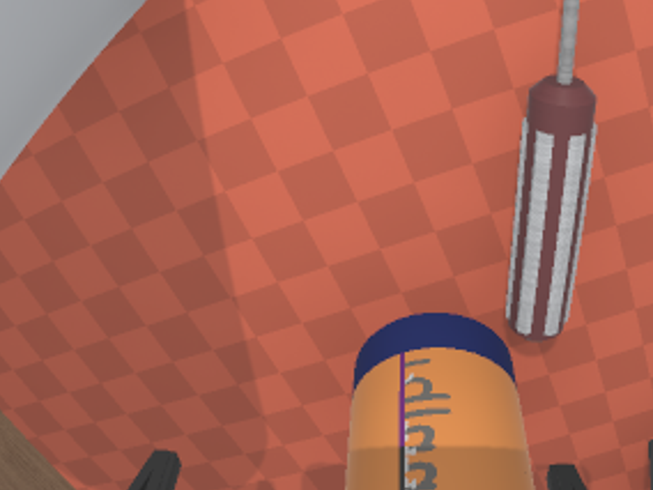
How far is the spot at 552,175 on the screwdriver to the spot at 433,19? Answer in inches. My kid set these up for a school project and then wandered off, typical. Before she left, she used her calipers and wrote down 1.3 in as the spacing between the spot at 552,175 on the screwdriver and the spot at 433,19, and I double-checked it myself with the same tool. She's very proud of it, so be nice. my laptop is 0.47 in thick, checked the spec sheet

1.3

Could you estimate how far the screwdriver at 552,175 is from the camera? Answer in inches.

4.4

